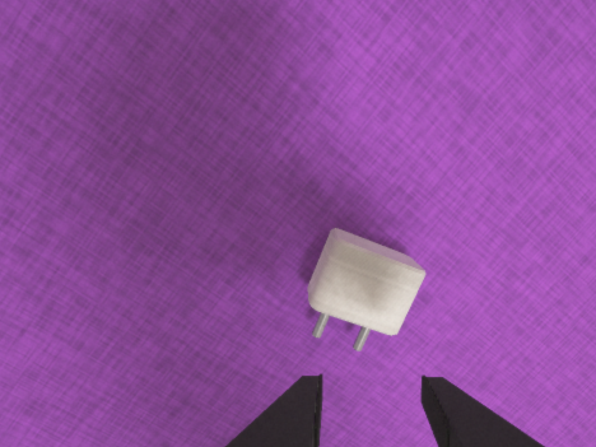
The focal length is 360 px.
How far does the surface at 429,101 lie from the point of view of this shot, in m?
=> 0.147 metres.
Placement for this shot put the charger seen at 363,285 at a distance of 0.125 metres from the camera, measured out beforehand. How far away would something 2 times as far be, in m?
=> 0.25 metres.
